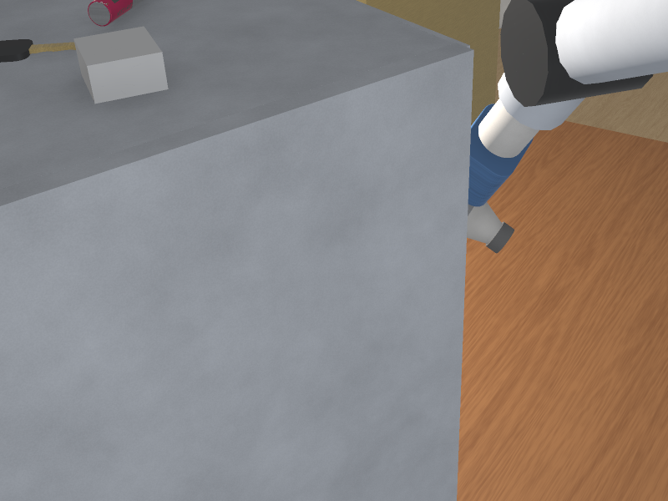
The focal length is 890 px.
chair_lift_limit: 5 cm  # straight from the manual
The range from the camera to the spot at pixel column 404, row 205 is 45.1 cm.
